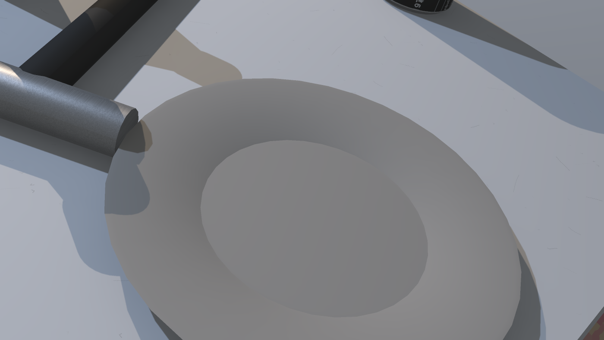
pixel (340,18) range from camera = 48 centimeters.
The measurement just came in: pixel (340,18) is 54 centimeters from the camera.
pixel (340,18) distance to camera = 54 centimeters.
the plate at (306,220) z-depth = 34 centimeters.
